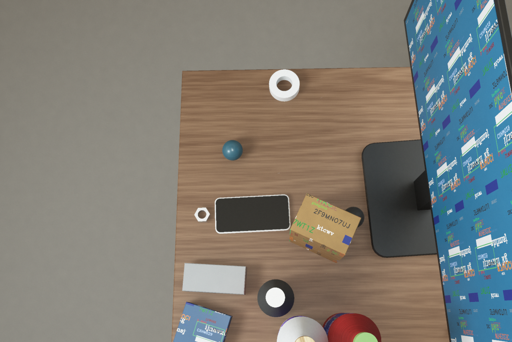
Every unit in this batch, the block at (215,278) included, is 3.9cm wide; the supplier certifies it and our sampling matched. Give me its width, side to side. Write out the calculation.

Actual span ≈ 3.9 cm (from the question)
So the width is 3.9 cm.
